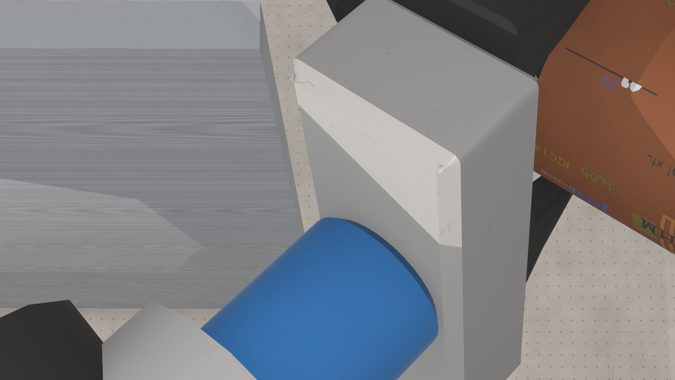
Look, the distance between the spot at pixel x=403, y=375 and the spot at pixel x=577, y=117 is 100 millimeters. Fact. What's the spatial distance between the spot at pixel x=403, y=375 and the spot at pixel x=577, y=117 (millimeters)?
It's 100 millimeters, as stated.
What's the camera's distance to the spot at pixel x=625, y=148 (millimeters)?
302 millimeters.
